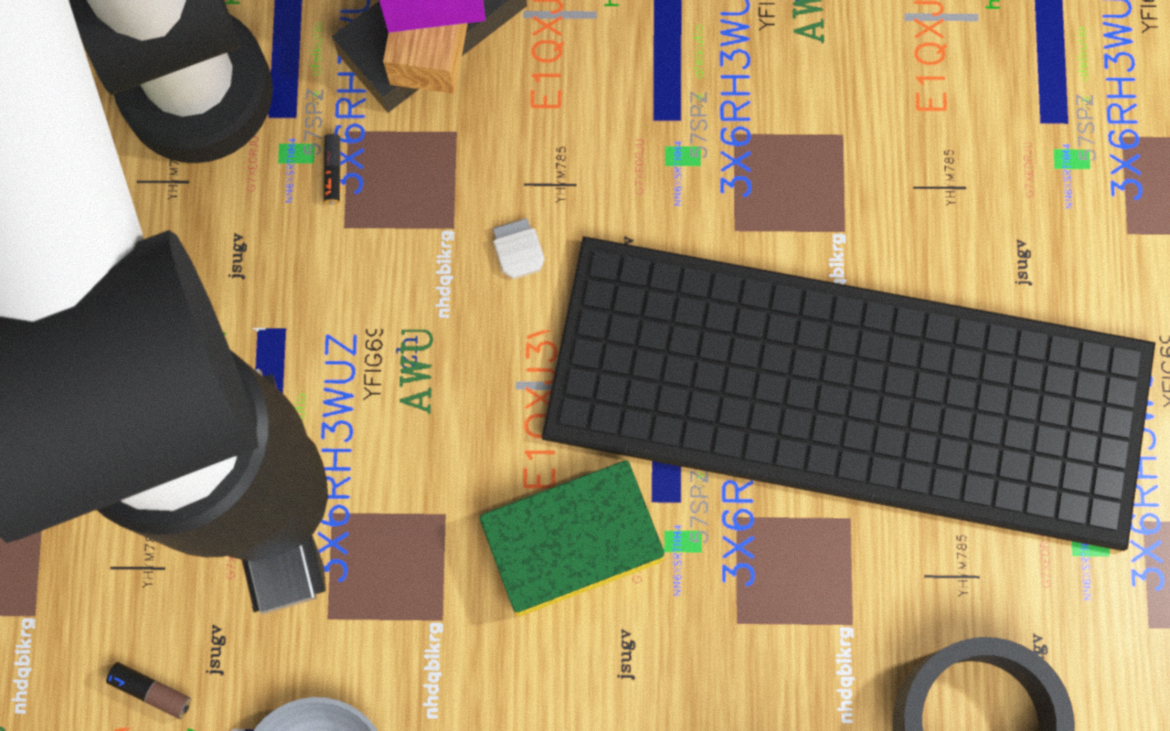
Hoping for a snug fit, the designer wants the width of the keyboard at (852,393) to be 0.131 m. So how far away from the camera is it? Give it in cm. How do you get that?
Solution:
Actual size ≈ 13.1 cm
Endpoints: (834, 495), (873, 289)
Size in pixels = sqrt((873 - 834)^2 + (495 - 289)^2) = 210 px
Focal length ≈ 1930 px
Depth = focal length * actual size / size in pixels = 1930 * 13.1 / 210 = 120.4 cm
